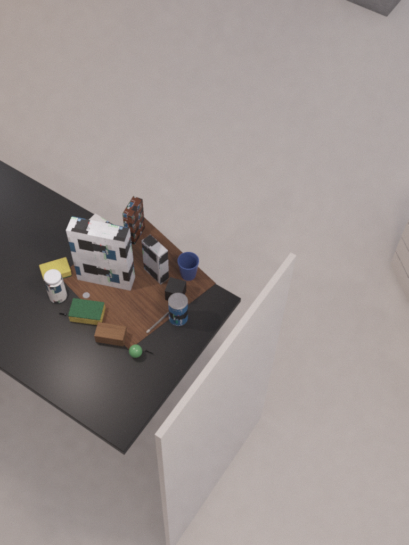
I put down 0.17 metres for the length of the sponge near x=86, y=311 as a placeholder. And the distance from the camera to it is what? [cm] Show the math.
Physical span ≈ 11.7 cm
Edges: (70, 309), (103, 313)
Apparent span = √((103 − 70)² + (313 − 309)²) = 33 px
Focal length ≈ 730 px
Distance from the camera = focal length × physical span ÷ apparent span = 730 × 11.7 ÷ 33 = 258.8 cm
